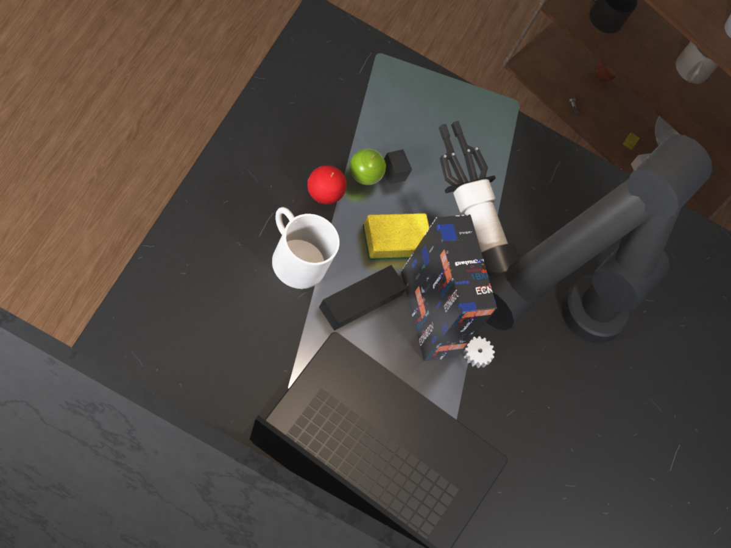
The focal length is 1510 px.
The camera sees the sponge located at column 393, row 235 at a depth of 246 cm.
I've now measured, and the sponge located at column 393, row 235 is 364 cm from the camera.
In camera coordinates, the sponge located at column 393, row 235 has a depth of 364 cm.
